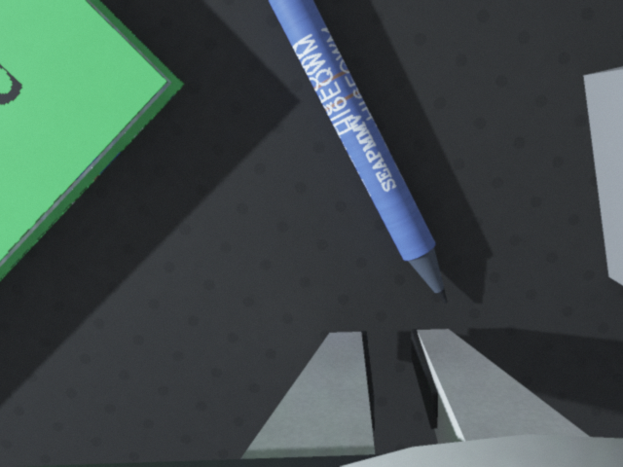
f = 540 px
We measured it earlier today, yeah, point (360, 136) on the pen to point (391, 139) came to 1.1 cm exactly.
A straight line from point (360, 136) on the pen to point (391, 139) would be 1.1 cm long.
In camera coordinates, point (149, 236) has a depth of 13 cm.
